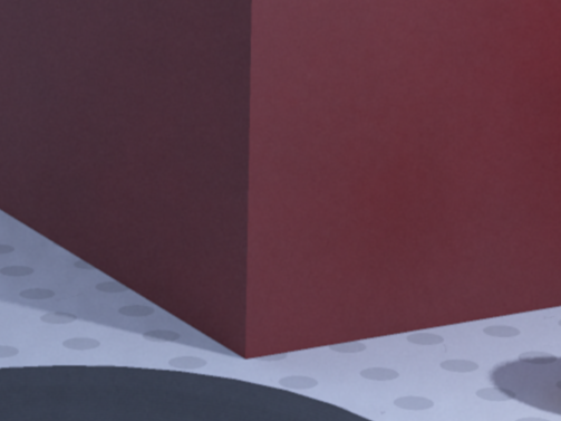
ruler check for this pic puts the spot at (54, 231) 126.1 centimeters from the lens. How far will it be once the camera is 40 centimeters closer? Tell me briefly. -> It works out to 86.1 centimeters.
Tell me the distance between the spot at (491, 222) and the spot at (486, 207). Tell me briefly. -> It comes to 0.8 centimeters.
